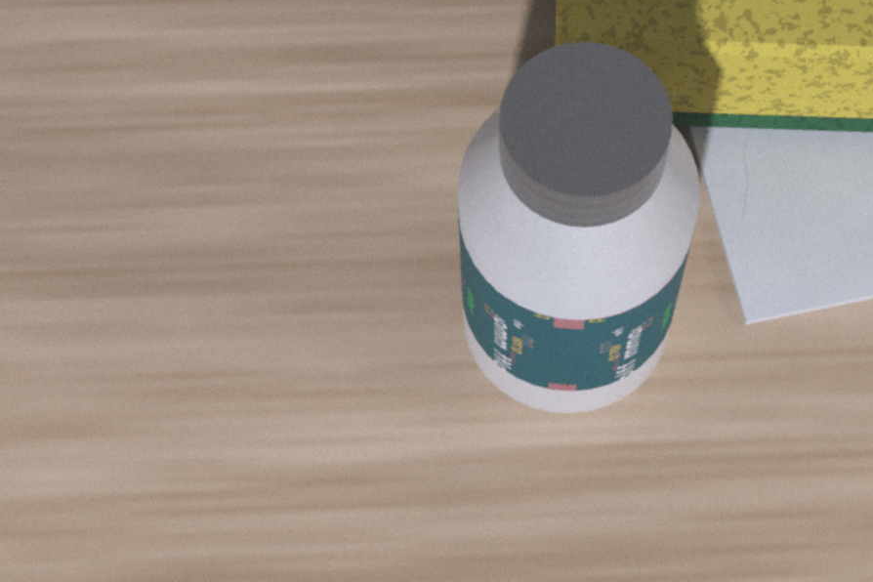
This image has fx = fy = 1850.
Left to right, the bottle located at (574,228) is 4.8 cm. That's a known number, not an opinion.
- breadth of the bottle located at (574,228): 4.8 cm.
